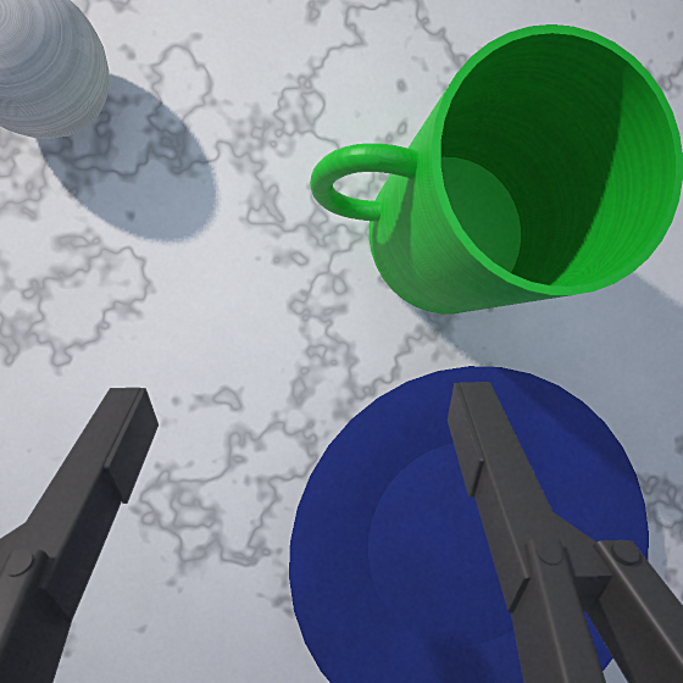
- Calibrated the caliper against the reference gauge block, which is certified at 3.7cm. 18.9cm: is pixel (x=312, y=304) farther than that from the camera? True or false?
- True.
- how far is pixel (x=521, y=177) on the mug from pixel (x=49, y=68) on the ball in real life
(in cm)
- 22.4cm.
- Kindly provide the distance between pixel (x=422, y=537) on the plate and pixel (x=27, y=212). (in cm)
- 27.2cm.
